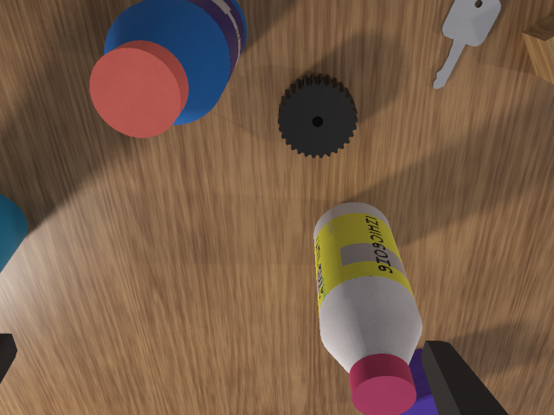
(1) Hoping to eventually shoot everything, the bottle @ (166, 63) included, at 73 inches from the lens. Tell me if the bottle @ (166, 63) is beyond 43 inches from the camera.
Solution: No.
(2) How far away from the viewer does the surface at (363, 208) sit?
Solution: 12 inches.
